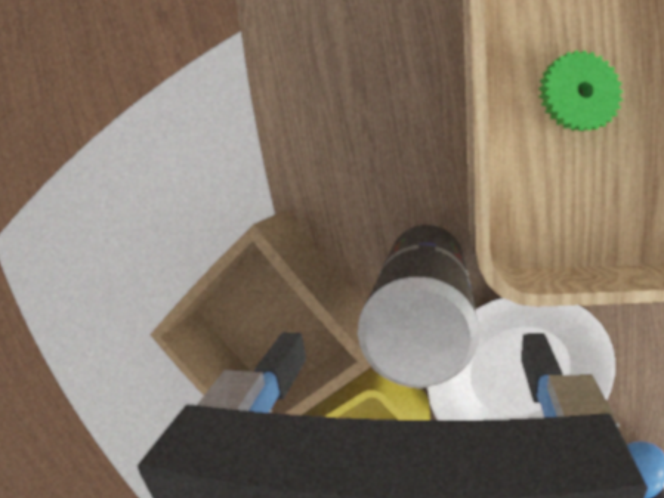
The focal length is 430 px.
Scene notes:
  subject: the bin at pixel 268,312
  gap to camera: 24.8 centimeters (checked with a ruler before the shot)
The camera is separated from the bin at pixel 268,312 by 24.8 centimeters.
